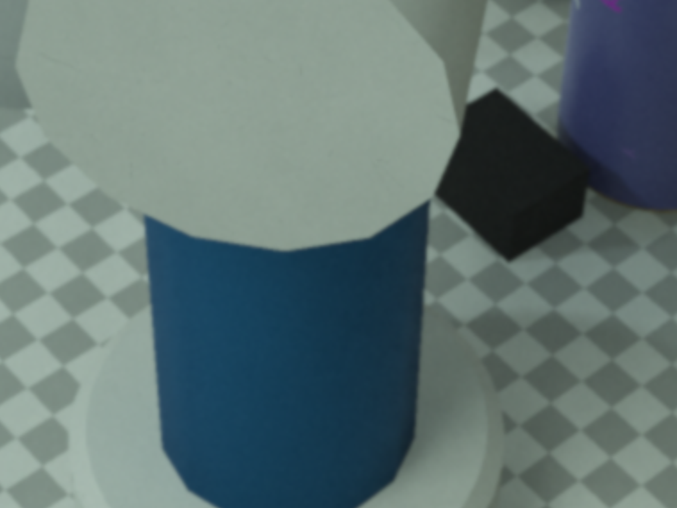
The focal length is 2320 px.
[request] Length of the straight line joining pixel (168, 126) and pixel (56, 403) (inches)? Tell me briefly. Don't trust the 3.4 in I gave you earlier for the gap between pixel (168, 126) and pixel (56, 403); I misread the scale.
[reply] It's about 7.3 in.
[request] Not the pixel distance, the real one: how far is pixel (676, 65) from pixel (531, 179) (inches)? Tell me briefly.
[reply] Around 2 in.
